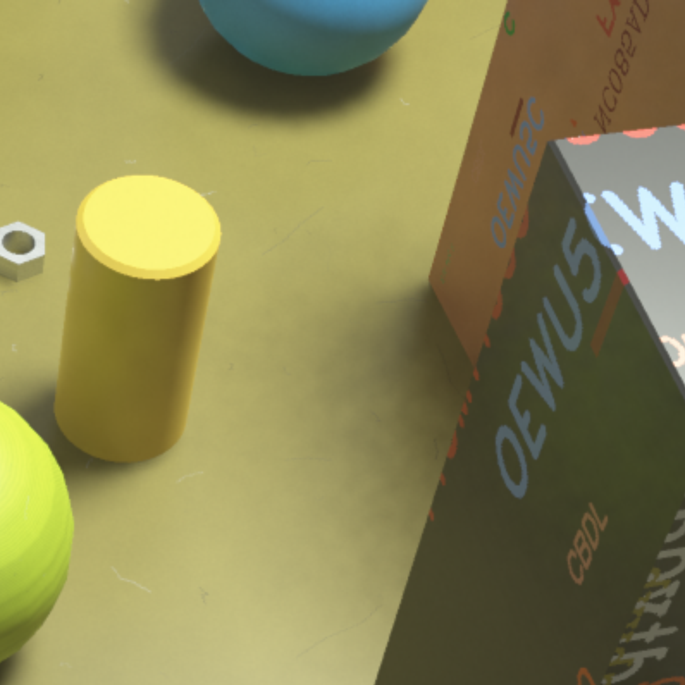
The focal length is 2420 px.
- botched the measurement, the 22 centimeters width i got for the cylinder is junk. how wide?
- Just about 3 centimeters.
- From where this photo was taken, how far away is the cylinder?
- The cylinder sits about 52.8 centimeters away.
